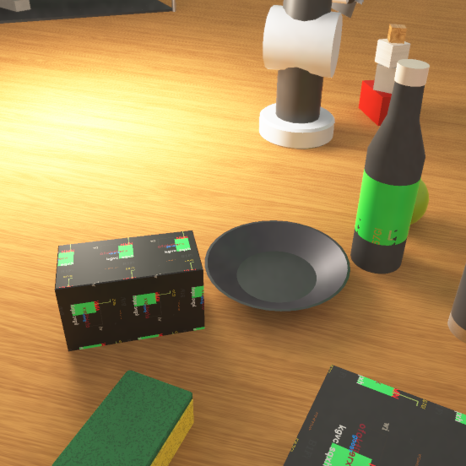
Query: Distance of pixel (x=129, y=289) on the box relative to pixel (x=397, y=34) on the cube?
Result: about 0.663 metres
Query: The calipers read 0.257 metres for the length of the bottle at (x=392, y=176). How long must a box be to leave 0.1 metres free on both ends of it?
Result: 0.457 metres
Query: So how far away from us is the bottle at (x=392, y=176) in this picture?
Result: about 0.591 metres
